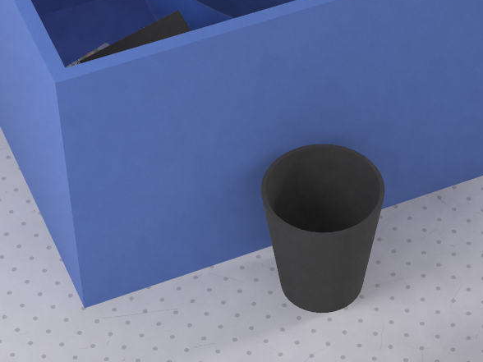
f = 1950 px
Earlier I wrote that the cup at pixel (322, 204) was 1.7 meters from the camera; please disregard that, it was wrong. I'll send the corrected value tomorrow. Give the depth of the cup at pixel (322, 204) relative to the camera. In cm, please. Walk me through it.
Actual span: about 7.6 cm
Endpoints: (265, 214), (373, 240)
Span in pixels = sqrt((373 - 265)^2 + (240 - 214)^2) = 111 px
Depth = focal length * actual span / span in pixels = 1950 * 7.6 / 111 = 133.5 cm
